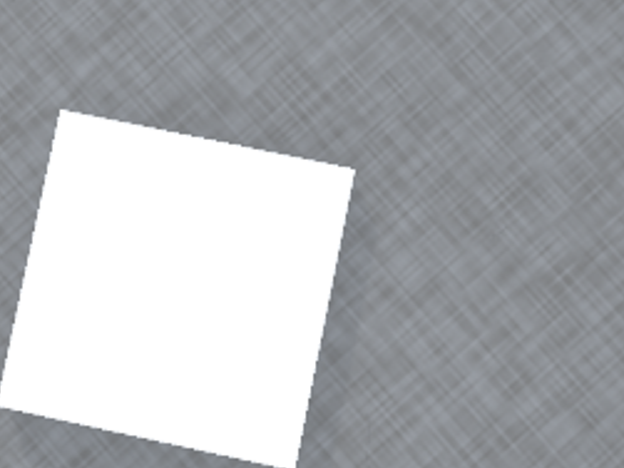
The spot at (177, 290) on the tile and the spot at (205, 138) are 0.03 meters apart.
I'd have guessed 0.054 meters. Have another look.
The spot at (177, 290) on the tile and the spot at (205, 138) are 0.03 meters apart.
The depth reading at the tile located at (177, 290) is 0.169 meters.
